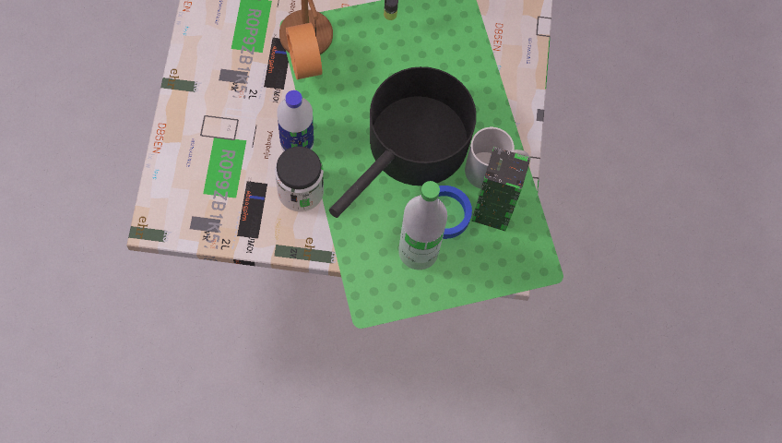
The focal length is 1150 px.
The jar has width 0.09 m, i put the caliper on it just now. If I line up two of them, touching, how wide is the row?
0.18 m.
